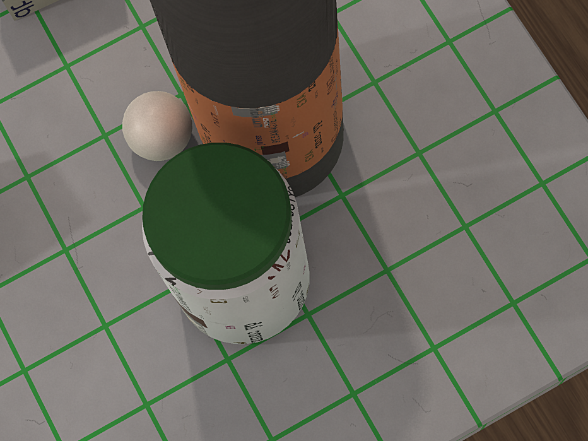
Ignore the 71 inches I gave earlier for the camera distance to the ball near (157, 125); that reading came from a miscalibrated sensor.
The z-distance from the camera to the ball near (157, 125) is 29.9 inches.
